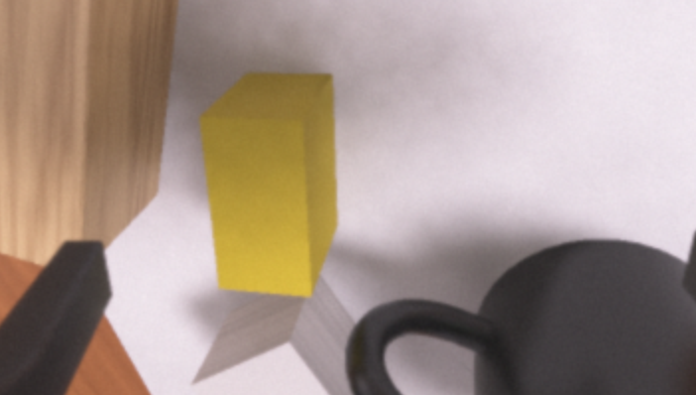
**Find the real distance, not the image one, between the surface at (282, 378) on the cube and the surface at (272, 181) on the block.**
Just about 60 millimetres.

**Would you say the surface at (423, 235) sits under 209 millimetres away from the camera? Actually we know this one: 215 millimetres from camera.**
no

